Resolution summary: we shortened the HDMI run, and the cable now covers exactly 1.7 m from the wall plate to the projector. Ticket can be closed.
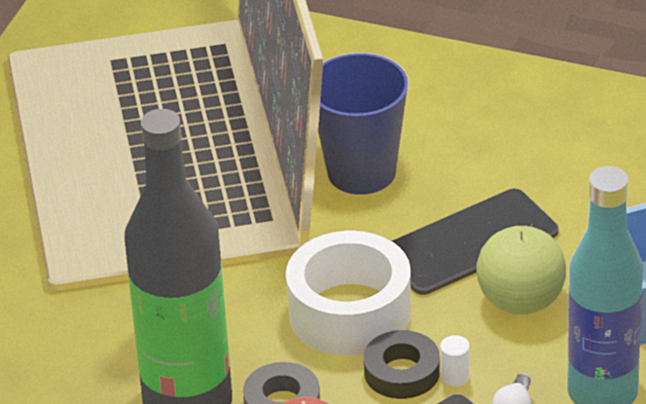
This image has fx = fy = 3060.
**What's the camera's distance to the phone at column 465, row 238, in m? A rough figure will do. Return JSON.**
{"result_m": 2.7}

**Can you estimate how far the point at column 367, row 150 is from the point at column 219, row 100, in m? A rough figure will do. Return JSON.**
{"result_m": 0.2}

